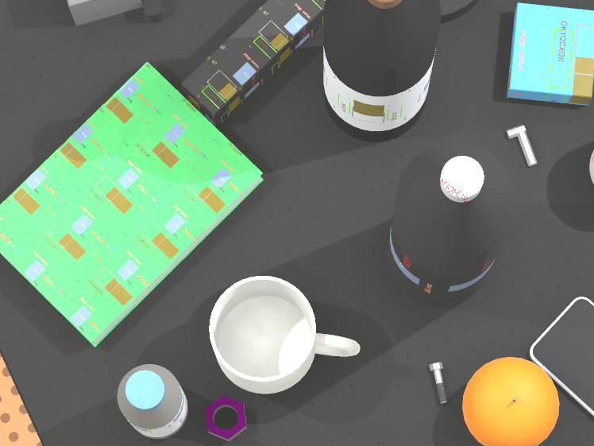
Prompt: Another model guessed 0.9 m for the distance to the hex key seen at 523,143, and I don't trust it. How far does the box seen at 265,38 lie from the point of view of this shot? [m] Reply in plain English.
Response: About 1.82 m.

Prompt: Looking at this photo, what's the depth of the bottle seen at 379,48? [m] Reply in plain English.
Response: About 1.6 m from the camera.

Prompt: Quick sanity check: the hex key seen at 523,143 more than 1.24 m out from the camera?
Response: yes

